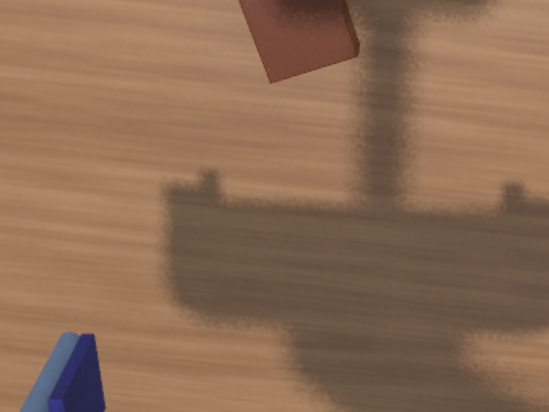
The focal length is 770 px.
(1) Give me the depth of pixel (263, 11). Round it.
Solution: ~22 cm.
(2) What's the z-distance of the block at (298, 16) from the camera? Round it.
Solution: ~22 cm.
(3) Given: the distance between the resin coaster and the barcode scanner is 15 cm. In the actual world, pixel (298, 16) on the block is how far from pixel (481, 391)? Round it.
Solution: ~16 cm.
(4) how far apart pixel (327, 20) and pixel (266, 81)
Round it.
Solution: ~4 cm.
